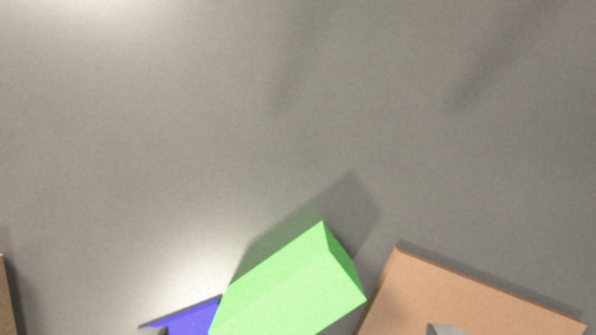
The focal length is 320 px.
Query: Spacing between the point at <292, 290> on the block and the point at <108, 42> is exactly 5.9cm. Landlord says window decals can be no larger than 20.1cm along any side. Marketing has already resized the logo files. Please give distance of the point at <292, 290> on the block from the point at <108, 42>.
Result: I'll go with the given 5.9cm.
